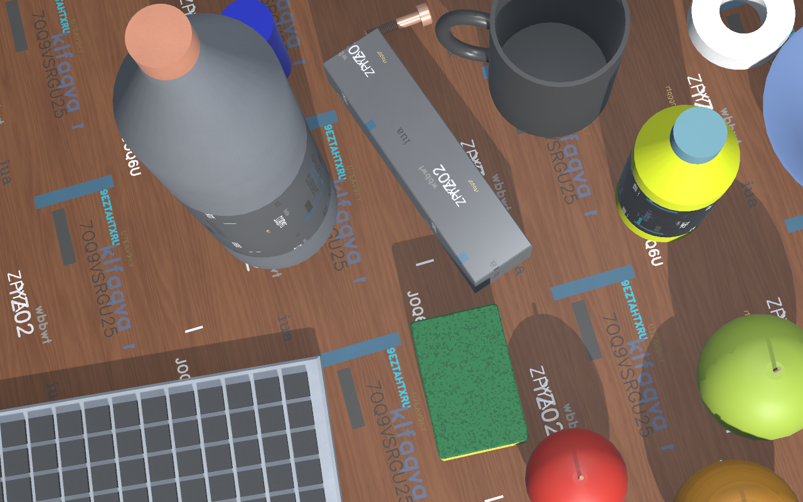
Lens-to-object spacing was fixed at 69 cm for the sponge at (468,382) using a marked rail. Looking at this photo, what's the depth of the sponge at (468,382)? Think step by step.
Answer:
Depth = 69.0 cm (as stated)
So the depth is 69.0 cm.
